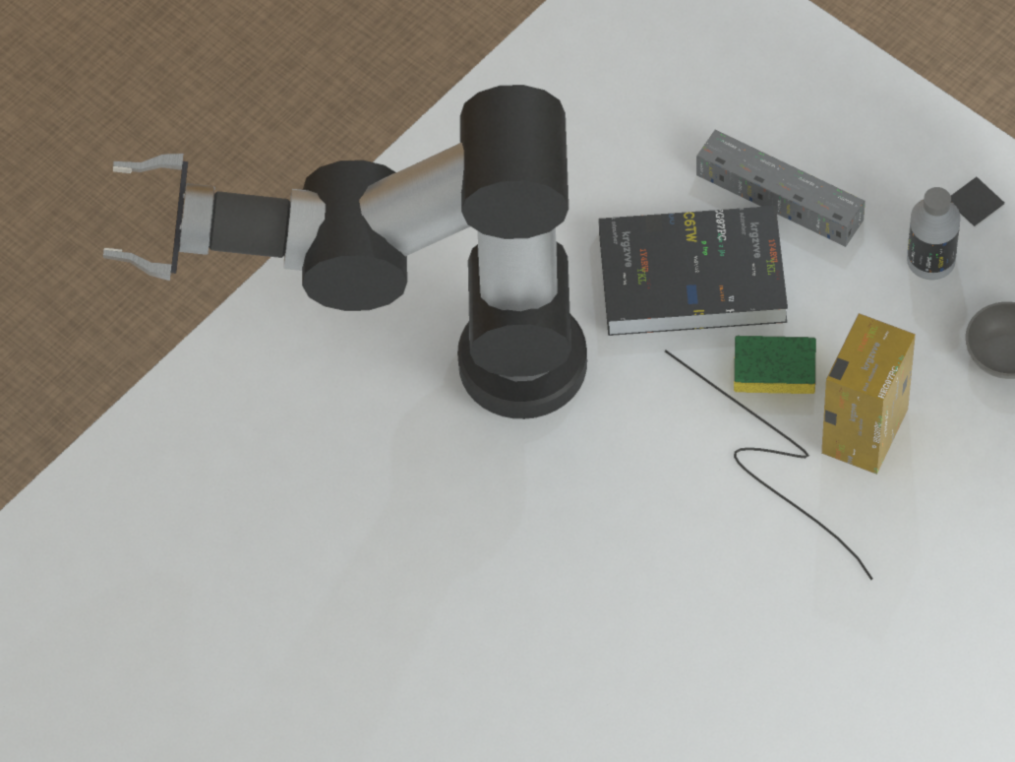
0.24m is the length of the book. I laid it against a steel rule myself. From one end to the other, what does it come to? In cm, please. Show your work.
Real span: about 24.0 cm, as given
Answer: 24.0 cm
